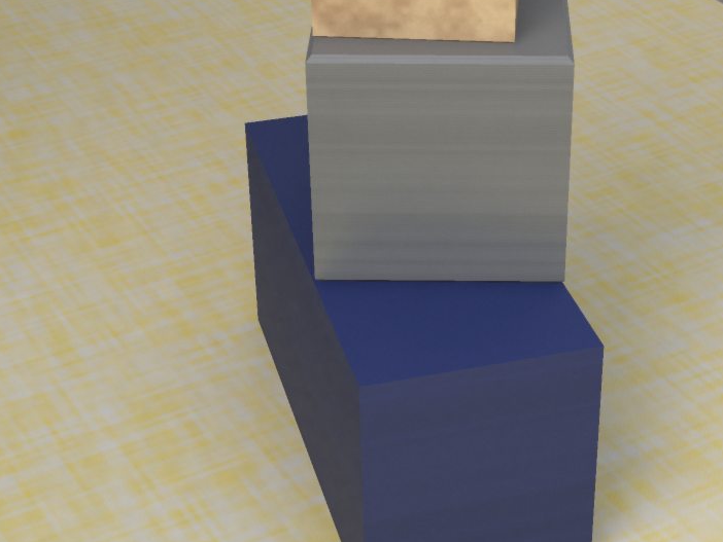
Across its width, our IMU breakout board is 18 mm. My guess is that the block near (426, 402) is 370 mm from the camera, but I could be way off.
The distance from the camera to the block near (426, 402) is 323 mm.
